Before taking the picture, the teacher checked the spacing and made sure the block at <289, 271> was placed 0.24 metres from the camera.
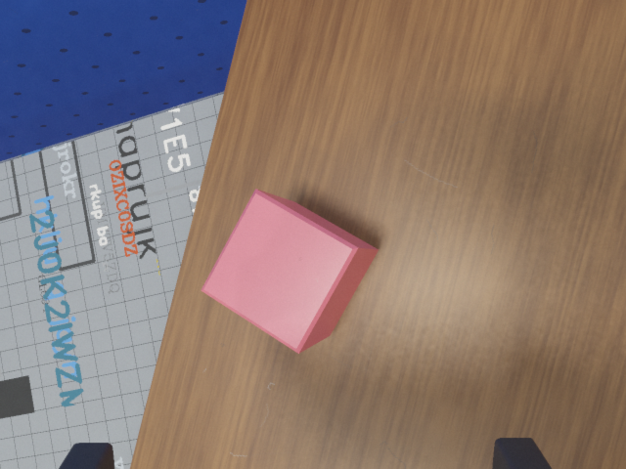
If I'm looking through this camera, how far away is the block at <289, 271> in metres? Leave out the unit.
0.24

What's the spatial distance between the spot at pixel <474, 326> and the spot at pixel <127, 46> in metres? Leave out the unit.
0.673

